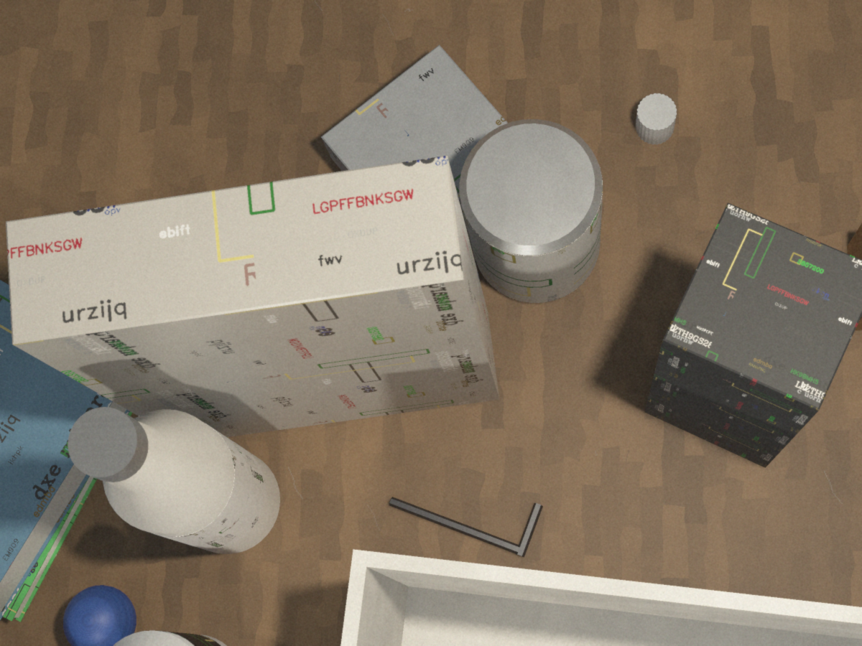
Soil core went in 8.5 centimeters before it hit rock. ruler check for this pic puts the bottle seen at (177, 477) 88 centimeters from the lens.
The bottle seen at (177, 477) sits 88 centimeters from the camera.
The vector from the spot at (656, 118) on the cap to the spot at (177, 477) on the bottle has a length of 46 centimeters.
